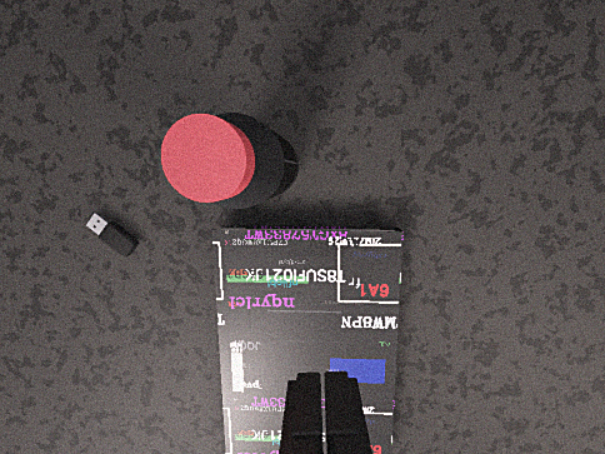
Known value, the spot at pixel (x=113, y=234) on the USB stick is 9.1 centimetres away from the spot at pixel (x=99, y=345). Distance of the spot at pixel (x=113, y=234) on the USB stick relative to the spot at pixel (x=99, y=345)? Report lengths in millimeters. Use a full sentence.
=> As the crow flies, the spot at pixel (x=113, y=234) on the USB stick to the spot at pixel (x=99, y=345) is 91mm.
